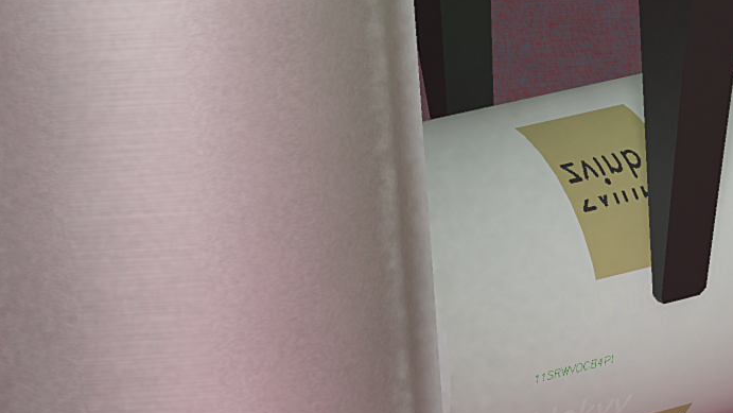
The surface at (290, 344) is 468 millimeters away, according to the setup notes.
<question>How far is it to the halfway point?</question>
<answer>234 millimeters</answer>
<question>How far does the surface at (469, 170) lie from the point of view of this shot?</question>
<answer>834 millimeters</answer>
